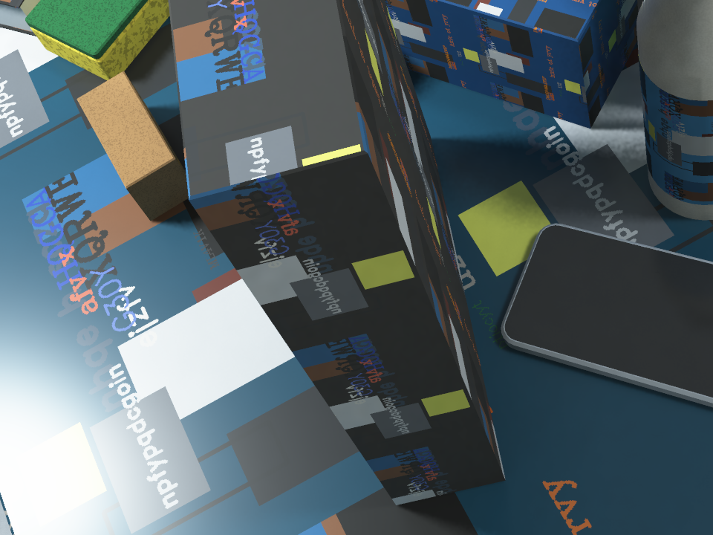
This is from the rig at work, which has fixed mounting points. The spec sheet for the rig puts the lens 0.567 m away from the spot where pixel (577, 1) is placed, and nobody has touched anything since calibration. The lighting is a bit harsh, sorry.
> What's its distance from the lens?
0.567 m.
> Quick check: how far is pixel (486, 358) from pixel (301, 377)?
Approx. 0.084 m.
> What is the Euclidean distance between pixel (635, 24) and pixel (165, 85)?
Approx. 0.24 m.
